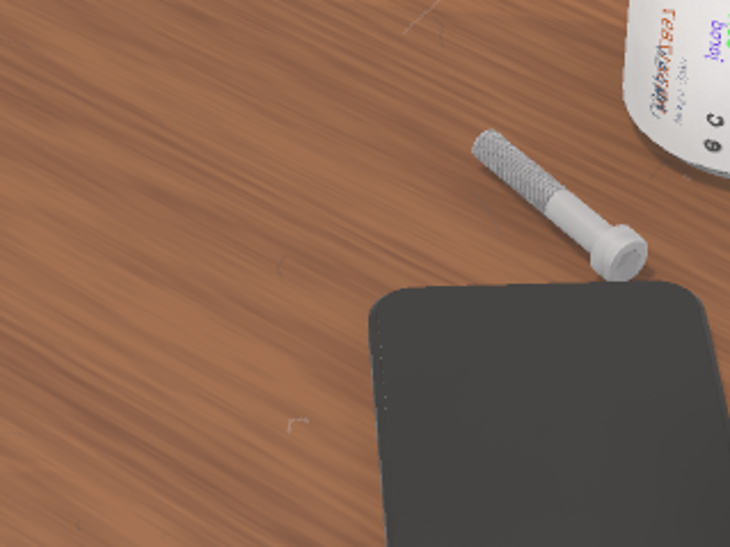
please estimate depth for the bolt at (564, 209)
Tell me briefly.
I'd say 68.3 centimetres.
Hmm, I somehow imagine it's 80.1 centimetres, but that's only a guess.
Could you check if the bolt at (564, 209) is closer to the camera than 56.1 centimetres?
No.
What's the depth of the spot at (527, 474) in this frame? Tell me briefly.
It's 61.6 centimetres away.
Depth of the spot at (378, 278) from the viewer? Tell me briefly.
Depth: 67.8 centimetres.
